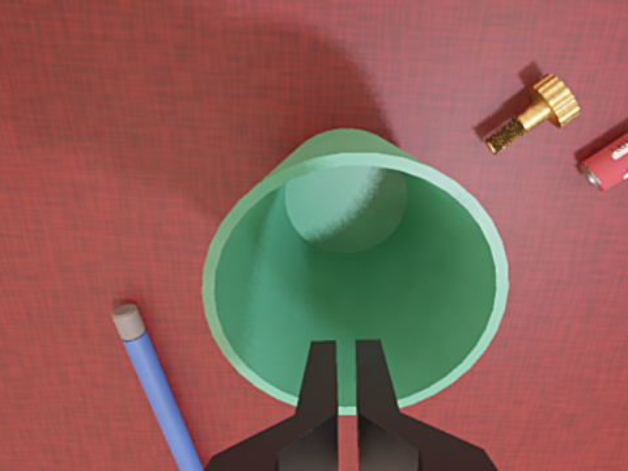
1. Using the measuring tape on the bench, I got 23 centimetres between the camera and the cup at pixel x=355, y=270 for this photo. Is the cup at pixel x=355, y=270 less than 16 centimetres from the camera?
No.
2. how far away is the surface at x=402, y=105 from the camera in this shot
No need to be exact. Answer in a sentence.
The scene depth at the surface at x=402, y=105 is 21 centimetres.
